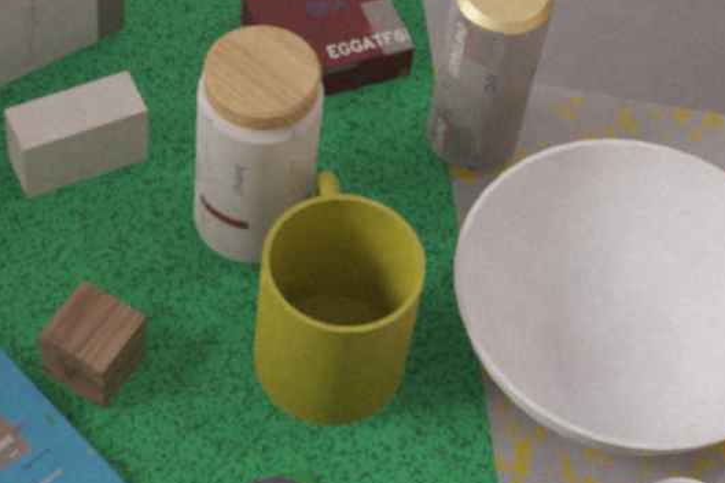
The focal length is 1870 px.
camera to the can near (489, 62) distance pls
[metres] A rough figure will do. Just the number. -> 0.99
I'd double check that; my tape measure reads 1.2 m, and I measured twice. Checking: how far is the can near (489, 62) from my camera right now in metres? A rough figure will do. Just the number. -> 1.2
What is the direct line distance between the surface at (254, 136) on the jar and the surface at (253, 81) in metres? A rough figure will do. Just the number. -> 0.03
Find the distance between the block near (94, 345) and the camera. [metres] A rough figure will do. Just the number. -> 1.15
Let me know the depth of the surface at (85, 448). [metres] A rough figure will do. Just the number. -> 1.14
